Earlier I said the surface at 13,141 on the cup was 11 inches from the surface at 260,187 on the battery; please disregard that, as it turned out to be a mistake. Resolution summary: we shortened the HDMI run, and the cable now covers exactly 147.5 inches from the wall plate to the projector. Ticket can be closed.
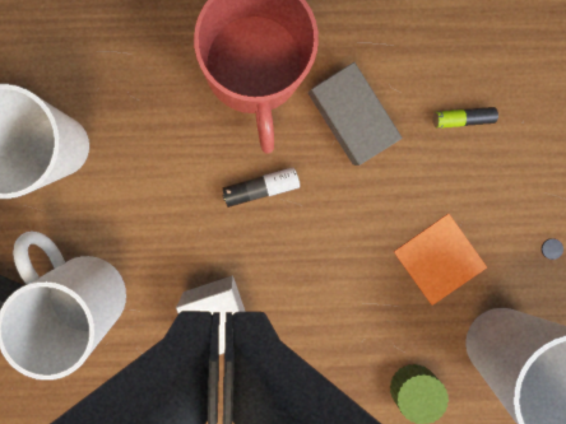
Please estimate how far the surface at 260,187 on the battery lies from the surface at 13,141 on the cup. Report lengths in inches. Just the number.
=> 8.3
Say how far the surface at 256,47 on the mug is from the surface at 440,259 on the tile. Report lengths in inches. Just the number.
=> 9.7
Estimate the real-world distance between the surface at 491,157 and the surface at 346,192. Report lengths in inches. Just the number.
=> 5.1
